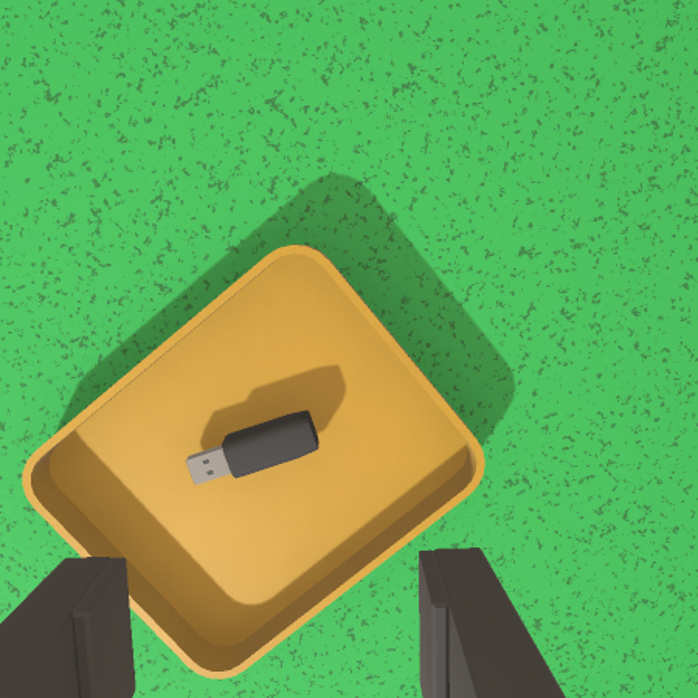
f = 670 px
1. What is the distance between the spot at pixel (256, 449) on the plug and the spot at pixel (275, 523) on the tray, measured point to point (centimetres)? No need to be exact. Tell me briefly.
roughly 3 centimetres
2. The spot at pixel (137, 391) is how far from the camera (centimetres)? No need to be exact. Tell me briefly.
It's 20 centimetres away.
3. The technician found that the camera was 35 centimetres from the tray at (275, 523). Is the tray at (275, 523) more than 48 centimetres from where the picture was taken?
no
